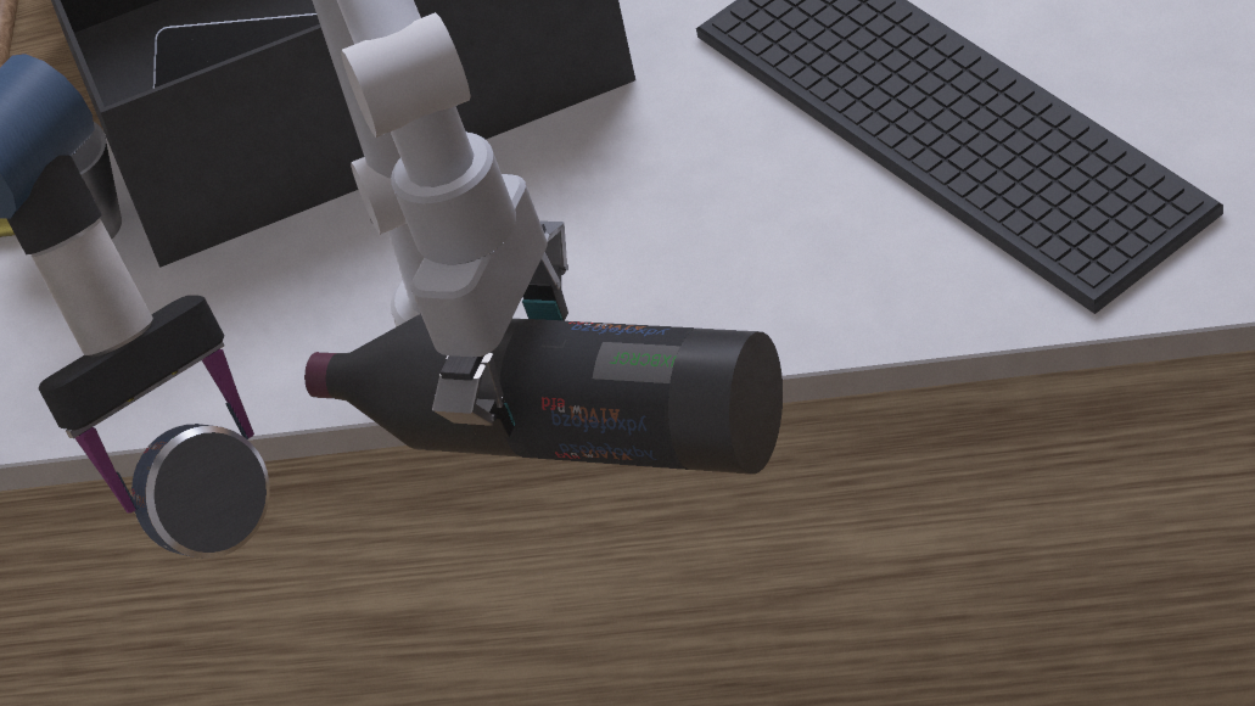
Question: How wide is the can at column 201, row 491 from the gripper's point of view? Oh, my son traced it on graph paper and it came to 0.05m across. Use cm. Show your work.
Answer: True span: about 5.0 cm (given)
So the width is 5.0 cm.
